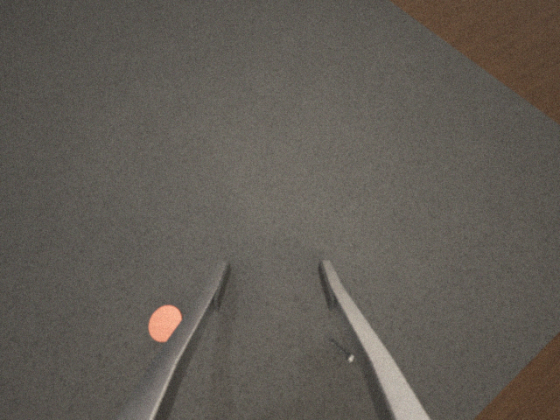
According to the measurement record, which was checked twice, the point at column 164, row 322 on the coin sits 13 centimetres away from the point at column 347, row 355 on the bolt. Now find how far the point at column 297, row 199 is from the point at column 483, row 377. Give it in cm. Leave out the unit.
17.7

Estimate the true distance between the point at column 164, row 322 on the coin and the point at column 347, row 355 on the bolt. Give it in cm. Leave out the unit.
13

